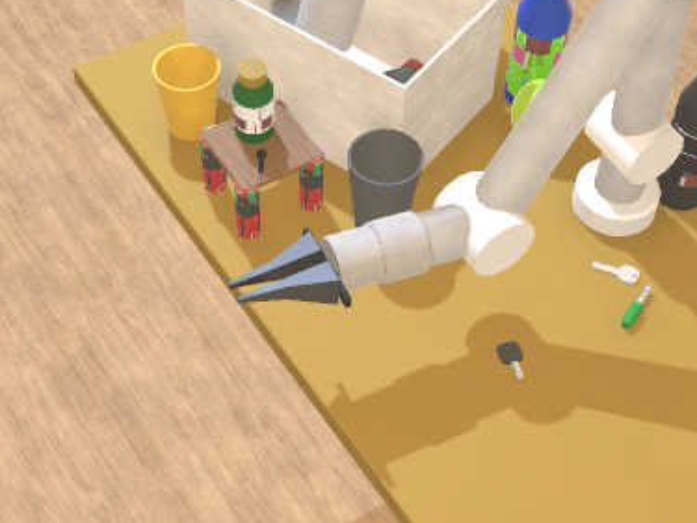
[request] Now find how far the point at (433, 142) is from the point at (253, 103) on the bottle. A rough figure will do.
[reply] 0.2 metres
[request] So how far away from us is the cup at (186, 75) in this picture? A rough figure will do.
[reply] 1.5 metres
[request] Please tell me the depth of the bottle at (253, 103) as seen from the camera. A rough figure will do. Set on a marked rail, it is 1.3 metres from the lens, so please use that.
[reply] 1.3 metres
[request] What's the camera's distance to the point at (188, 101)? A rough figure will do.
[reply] 1.4 metres
